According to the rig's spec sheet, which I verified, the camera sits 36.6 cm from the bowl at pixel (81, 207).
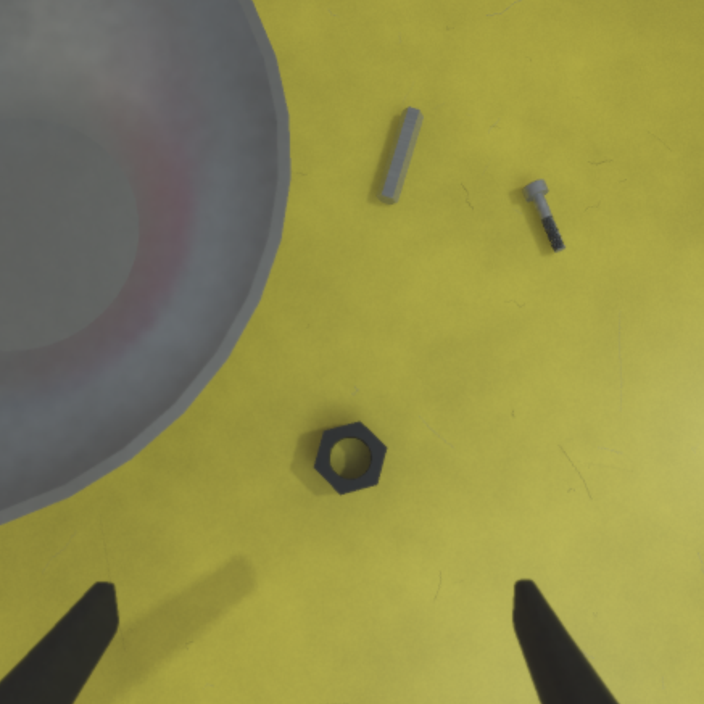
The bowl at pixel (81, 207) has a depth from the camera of 36.6 cm.
